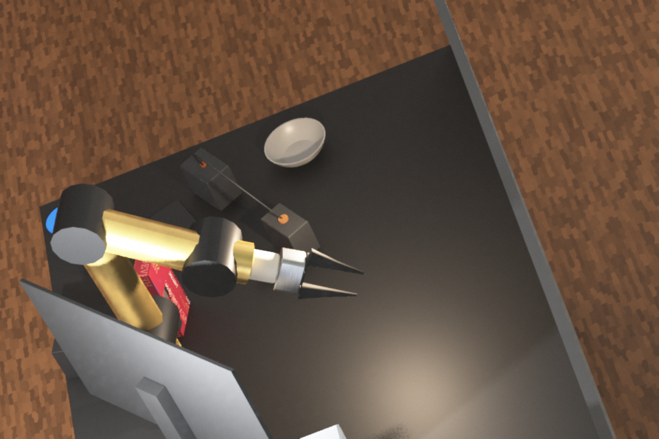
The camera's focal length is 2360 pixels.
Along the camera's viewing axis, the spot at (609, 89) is 6.13 metres out.
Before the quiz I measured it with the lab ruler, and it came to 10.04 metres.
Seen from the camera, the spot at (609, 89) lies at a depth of 10.04 metres.
